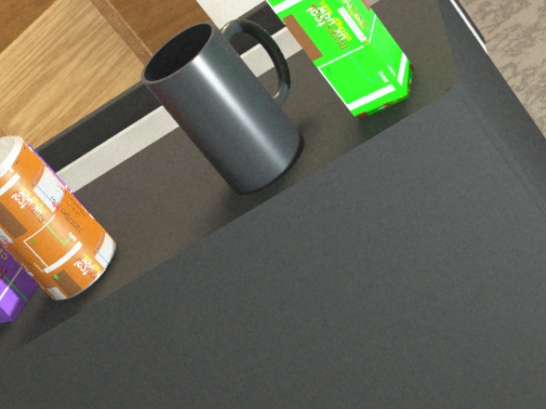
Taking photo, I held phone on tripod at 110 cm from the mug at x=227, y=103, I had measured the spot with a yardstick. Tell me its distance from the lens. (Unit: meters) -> That's given as 1.1m.
